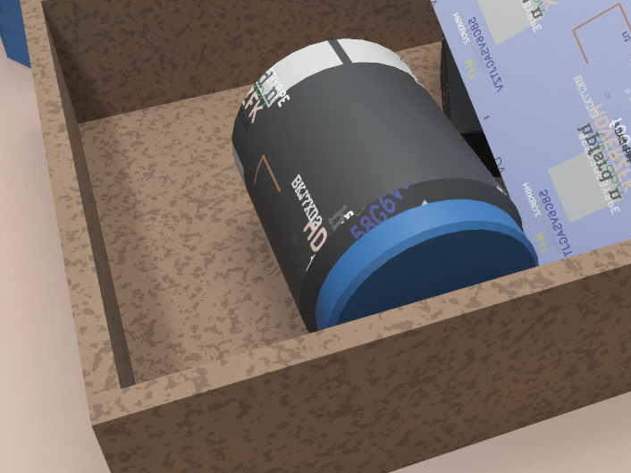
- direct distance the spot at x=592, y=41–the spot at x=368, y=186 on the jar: 92 mm
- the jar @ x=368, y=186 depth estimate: 282 mm
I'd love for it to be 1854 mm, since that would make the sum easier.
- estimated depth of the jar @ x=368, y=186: 282 mm
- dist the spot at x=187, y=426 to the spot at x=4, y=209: 215 mm
